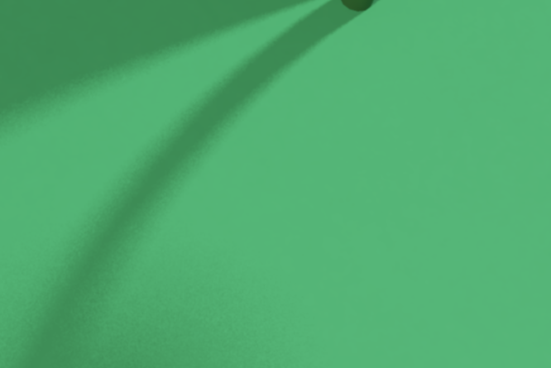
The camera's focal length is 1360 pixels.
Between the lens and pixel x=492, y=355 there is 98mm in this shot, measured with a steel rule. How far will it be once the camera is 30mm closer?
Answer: 68mm
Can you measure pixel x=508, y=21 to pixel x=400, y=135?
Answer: 19mm
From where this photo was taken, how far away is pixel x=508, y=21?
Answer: 122mm
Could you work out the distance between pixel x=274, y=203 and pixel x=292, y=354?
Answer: 14mm
